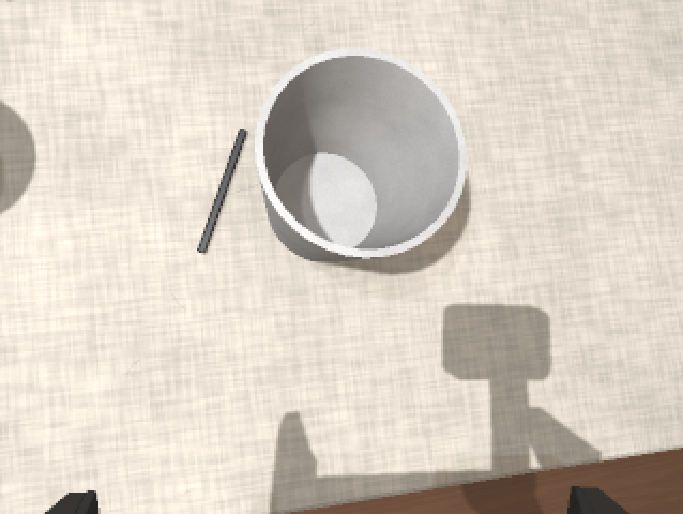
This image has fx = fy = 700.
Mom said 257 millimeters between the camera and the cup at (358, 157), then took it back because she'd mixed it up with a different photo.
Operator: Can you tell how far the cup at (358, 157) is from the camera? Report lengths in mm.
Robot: about 336 millimeters
